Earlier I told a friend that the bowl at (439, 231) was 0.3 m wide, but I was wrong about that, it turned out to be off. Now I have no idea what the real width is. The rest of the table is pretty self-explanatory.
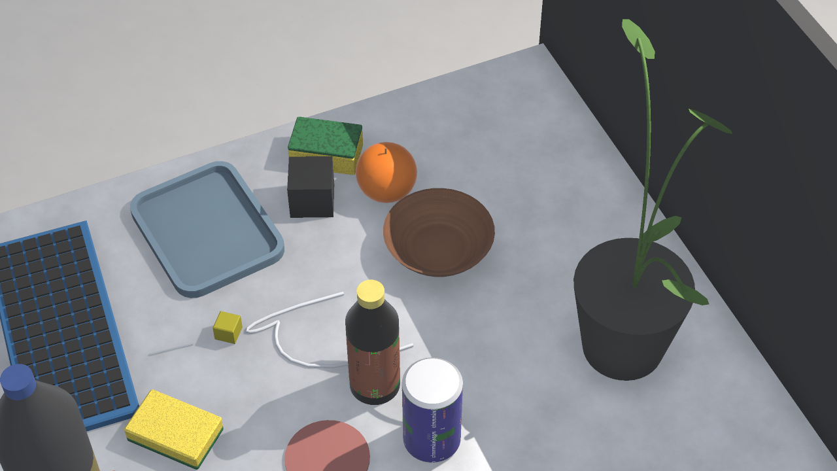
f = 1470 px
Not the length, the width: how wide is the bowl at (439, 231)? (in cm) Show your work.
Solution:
Distance ≈ 183.1 cm
Edges: (383, 232), (494, 232)
Size in the image = 494 - 383 = 111 px
Real size = distance · size in the image / focal length = 183.1 · 111 / 1470 = 13.8 cm
